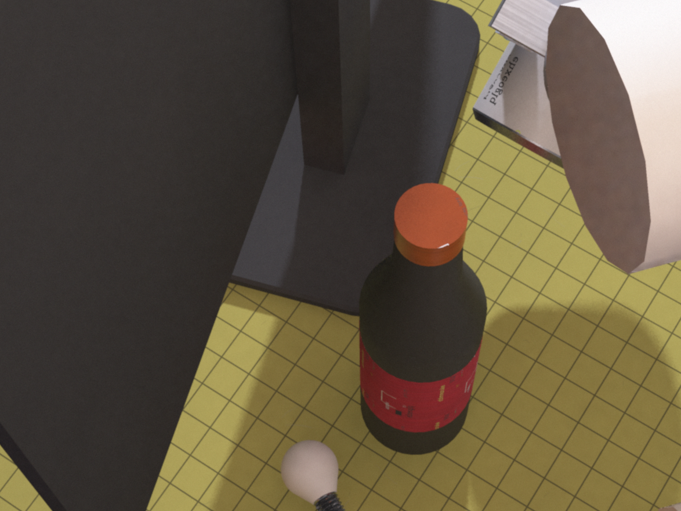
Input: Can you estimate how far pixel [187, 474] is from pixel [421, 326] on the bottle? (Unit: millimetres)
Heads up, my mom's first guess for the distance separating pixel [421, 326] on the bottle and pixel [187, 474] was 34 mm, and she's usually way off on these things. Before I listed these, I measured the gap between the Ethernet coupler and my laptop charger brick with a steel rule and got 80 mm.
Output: Straight line: 205 mm.
